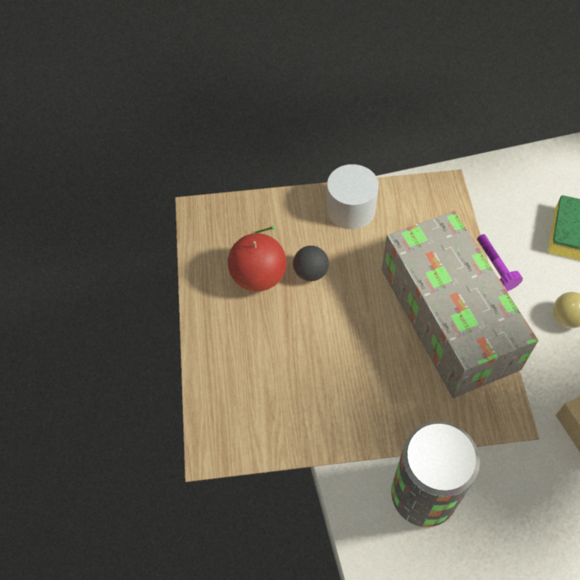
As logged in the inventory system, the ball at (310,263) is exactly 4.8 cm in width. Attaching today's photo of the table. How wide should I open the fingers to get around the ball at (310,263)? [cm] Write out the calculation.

Physical size = 4.8 cm (as stated)
No estimate is needed, so the answer is 4.8 cm.
